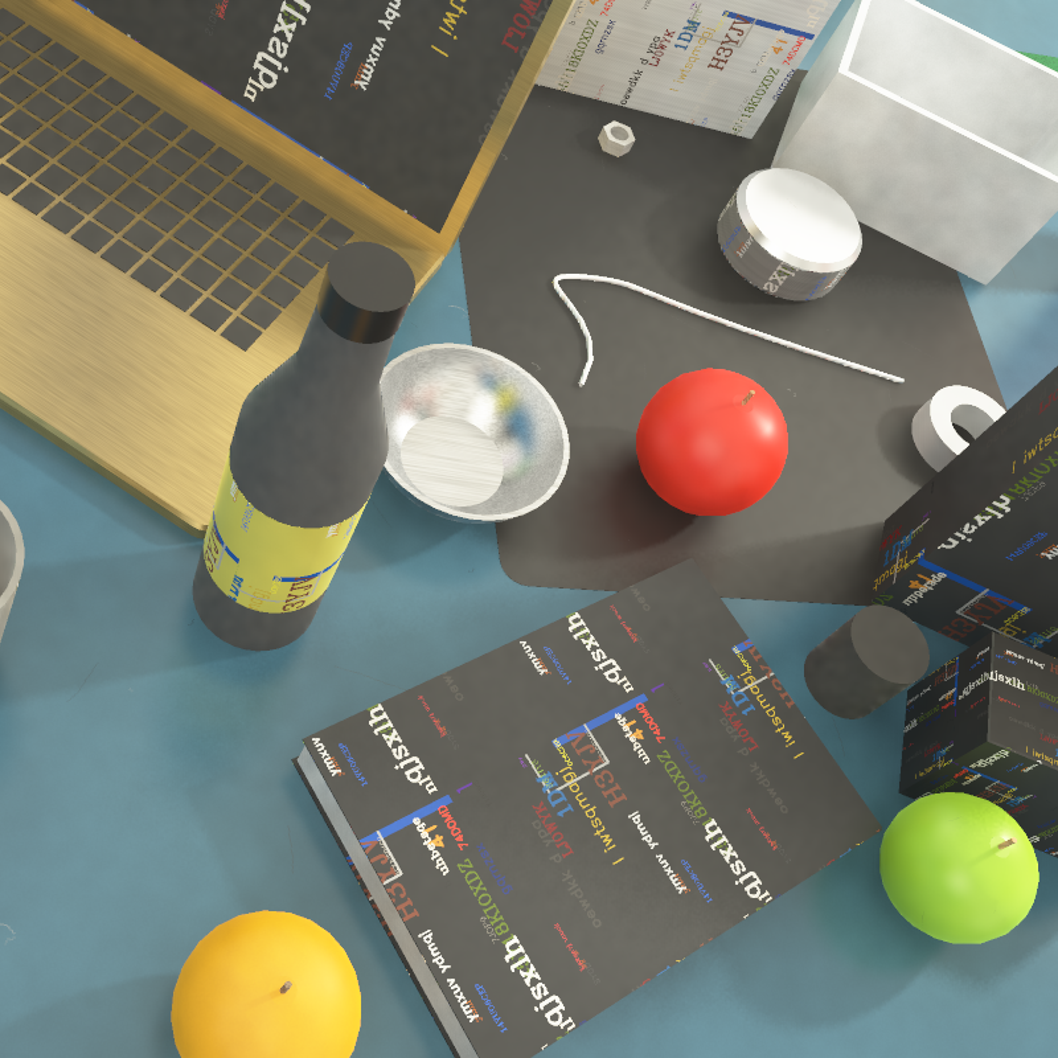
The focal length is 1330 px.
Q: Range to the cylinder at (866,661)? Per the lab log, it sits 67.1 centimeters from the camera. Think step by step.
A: Distance from the camera = 67.1 cm (your figure)
No estimate is needed, so the answer is 67.1 cm.
